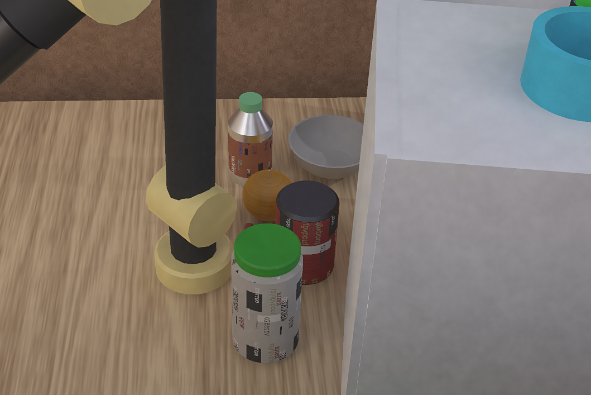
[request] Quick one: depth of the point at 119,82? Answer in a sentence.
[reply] The depth is 141.4 centimetres.
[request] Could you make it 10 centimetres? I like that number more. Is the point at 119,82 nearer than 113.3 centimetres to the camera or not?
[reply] No
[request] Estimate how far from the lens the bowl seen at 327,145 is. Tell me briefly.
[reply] Somewhere near 128.7 centimetres.
